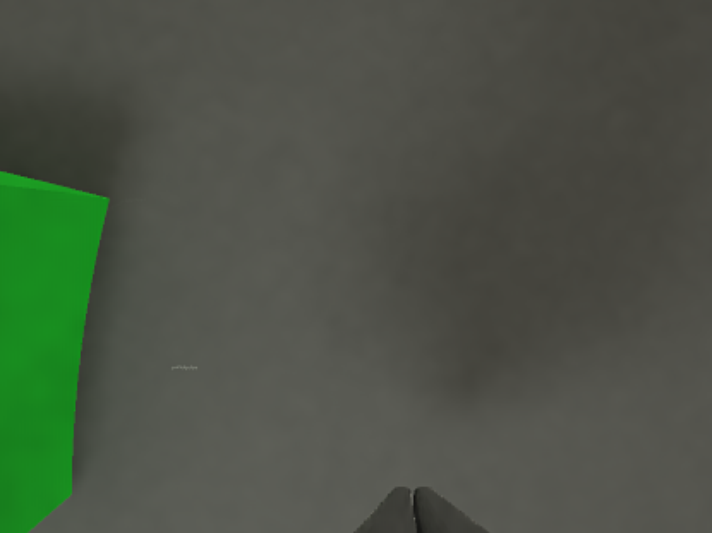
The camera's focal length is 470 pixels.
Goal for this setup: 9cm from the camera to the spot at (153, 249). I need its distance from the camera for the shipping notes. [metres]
0.152 meters
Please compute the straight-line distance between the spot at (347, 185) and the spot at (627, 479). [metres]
0.149 meters
